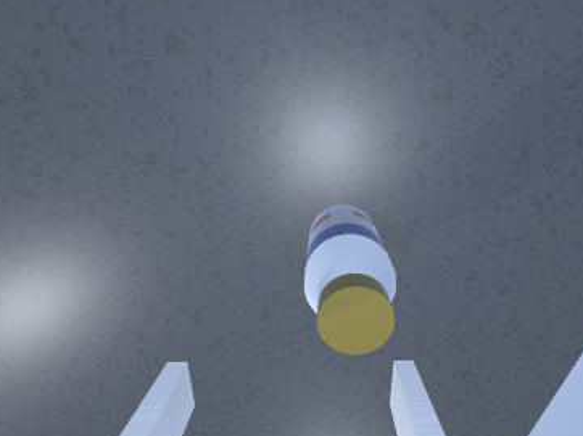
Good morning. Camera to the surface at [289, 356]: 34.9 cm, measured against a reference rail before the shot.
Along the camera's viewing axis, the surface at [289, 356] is 34.9 cm out.
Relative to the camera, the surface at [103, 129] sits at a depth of 31.3 cm.
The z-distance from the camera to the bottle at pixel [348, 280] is 18.2 cm.
